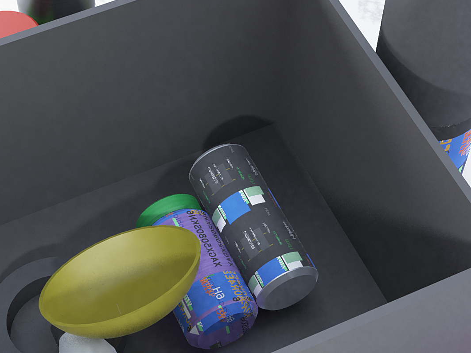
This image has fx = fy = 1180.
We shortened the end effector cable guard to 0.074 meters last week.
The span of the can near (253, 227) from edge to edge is 0.052 meters.
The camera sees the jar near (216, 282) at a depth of 0.892 meters.
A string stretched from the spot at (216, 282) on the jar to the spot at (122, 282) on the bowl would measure 0.072 meters.
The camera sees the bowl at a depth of 0.901 meters.
